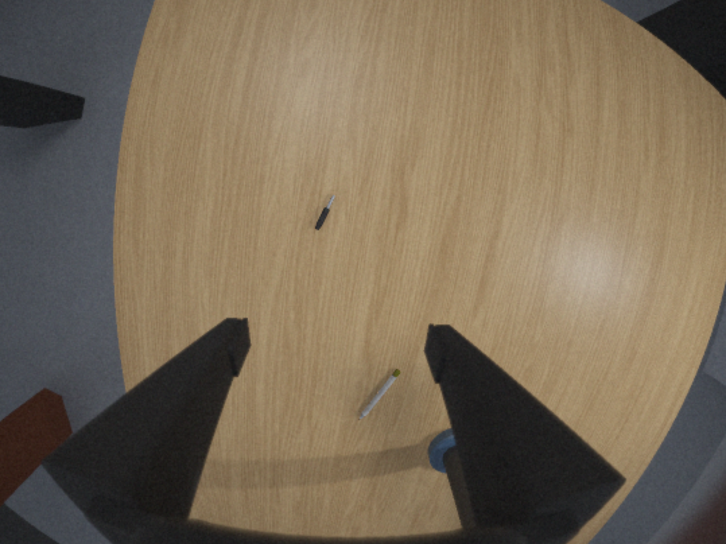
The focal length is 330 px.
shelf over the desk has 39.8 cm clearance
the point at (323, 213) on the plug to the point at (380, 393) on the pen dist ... 25 cm
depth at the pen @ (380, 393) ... 43.3 cm
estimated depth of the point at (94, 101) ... 107.7 cm
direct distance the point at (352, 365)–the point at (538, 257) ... 29 cm
